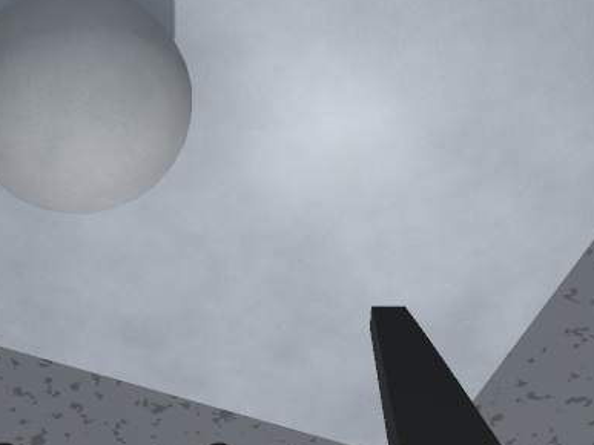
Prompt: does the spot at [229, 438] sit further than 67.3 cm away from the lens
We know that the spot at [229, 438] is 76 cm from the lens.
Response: yes

